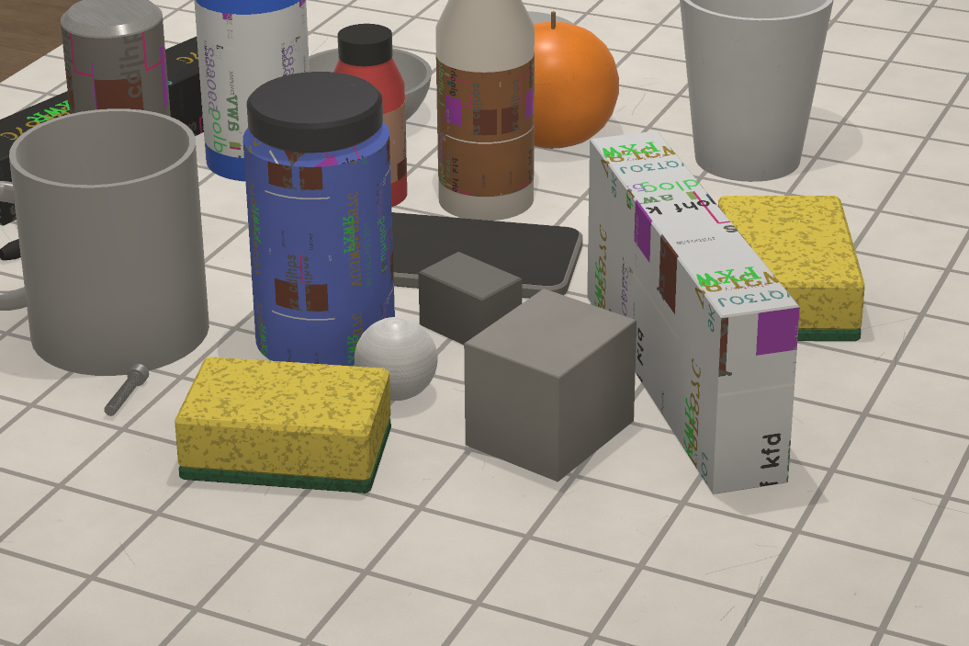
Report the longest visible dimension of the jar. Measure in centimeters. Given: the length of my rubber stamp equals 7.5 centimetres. 14
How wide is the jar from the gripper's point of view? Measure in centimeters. 6.8
